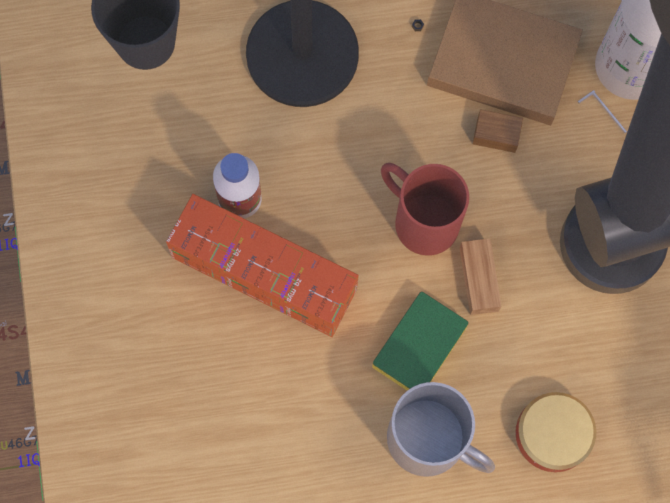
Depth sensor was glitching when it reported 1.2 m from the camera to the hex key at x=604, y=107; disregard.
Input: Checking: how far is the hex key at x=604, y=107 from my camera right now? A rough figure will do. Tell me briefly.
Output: The camera is 1.7 m from the hex key at x=604, y=107.
